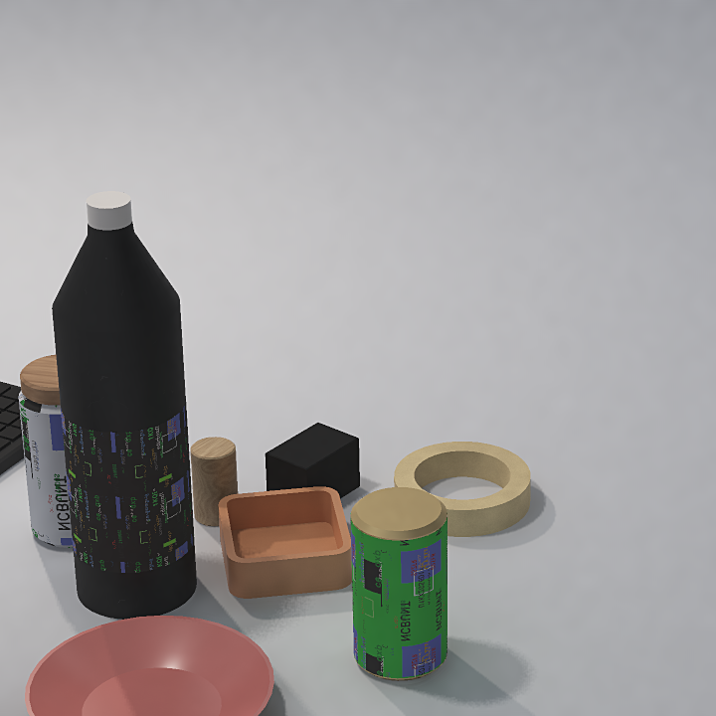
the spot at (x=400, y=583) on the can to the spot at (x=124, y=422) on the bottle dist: 0.22 m
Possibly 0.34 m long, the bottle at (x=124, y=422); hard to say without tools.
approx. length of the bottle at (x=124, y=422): 0.32 m
